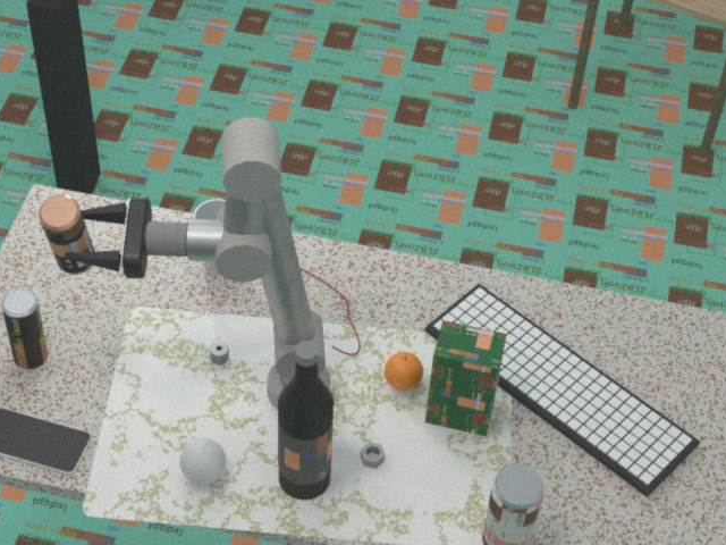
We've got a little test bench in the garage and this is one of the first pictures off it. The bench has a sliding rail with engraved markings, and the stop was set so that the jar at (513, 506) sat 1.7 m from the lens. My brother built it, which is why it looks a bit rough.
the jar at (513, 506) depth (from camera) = 1.7 m
